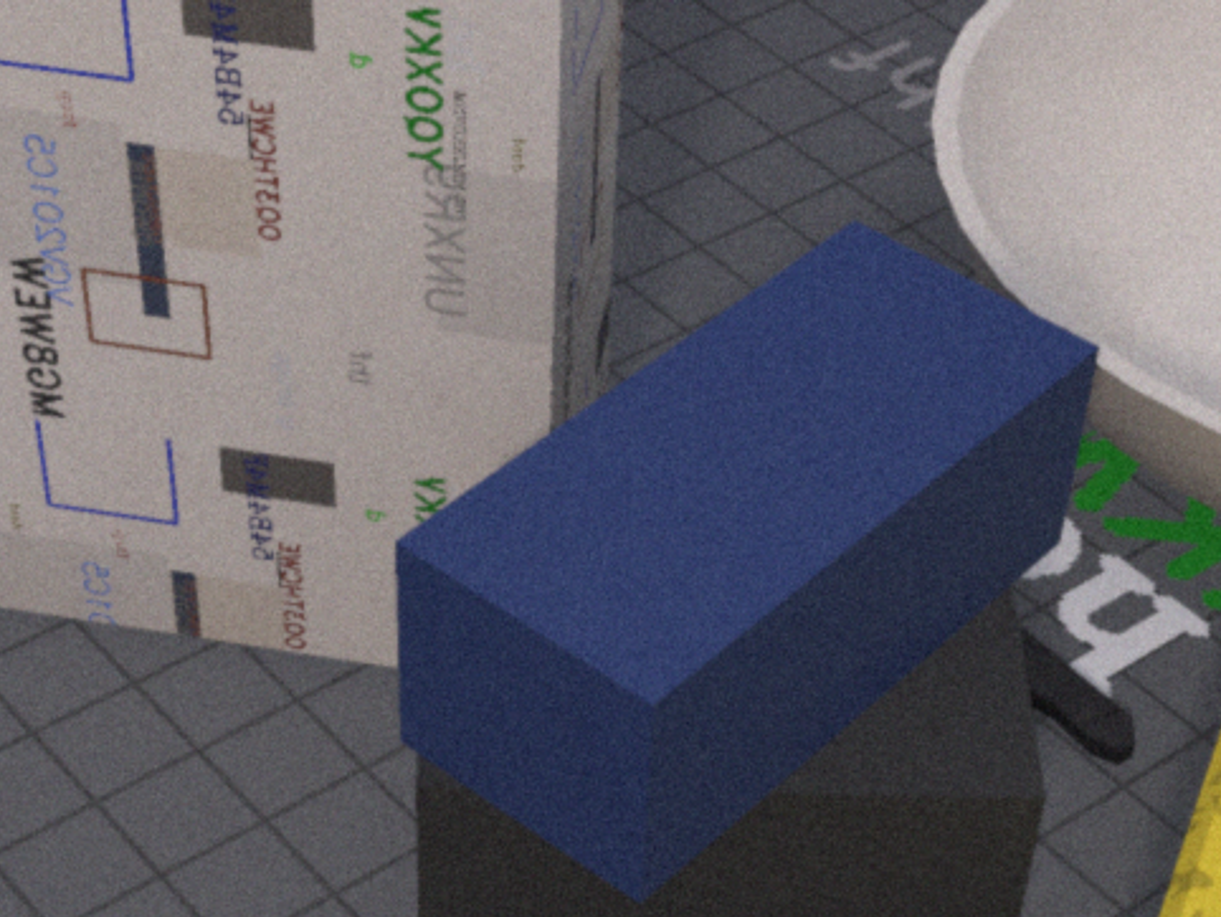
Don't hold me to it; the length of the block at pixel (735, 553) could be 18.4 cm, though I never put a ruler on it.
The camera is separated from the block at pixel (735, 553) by 24.3 cm.
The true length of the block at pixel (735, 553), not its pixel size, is 7.1 cm.
